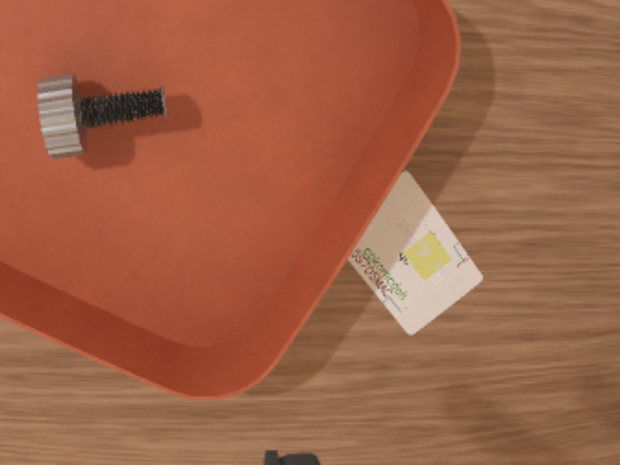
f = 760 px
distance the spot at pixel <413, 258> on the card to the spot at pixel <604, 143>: 0.13 m.
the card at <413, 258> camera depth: 0.418 m.
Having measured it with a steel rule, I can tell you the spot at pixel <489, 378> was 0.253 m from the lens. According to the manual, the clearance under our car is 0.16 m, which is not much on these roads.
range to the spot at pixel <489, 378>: 0.253 m.
